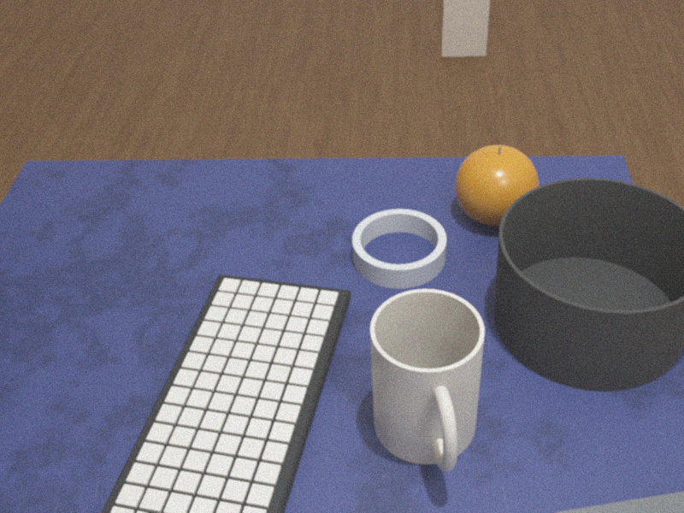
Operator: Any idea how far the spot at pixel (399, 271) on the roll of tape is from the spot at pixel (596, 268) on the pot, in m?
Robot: 0.189 m.
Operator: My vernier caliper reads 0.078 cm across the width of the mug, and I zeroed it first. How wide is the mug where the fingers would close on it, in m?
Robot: That 0.078 cm doesn't fit this picture. I'd estimate 0.078 m.
